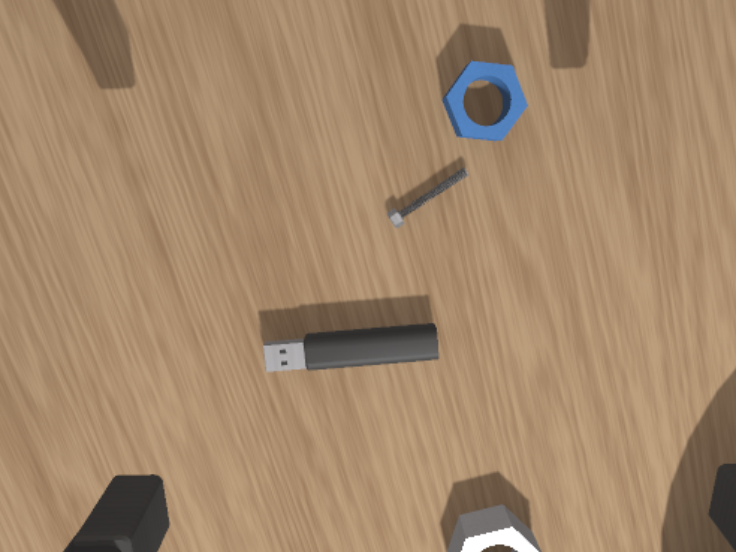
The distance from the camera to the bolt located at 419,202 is 18.3cm.
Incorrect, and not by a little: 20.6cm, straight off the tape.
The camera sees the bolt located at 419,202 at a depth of 20.6cm.
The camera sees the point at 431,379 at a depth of 22.1cm.
